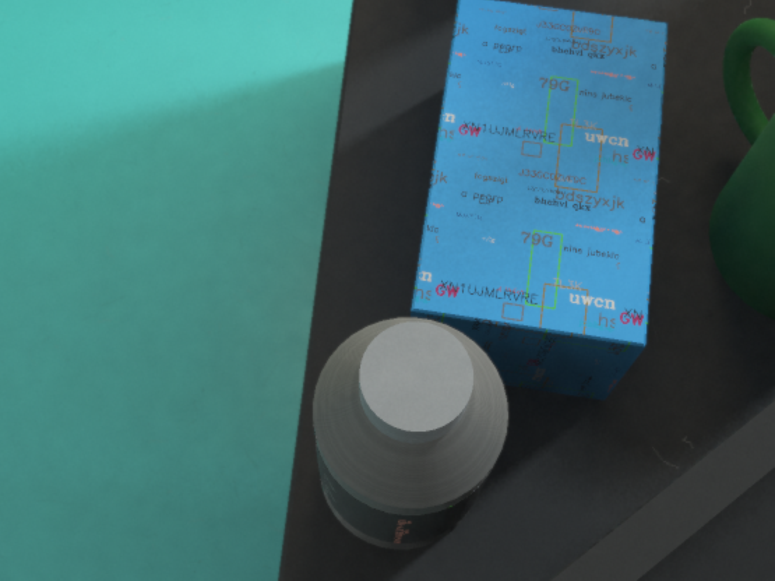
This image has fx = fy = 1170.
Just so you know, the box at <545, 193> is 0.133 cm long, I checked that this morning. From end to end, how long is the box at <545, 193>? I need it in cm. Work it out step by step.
0.133 cm can't be right, so I'll go by the picture.
Distance ≈ 41.2 cm
Edge pixels: (520, 386), (570, 11)
Apparent size = √((570 − 520)² + (386 − 11)²) = 378 px
Real size = distance × apparent size ÷ focal length = 41.2 × 378 ÷ 1170 = 13.3 cm
